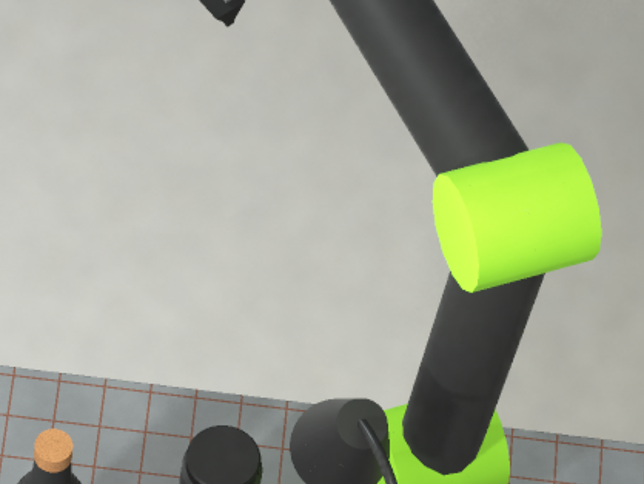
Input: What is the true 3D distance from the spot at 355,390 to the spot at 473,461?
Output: 1.22 metres.
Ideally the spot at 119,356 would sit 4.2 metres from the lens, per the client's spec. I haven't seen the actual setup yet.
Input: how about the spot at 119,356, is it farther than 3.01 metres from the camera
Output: Yes.
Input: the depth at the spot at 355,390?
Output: 4.21 metres.
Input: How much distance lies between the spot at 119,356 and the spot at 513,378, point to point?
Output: 0.45 metres.
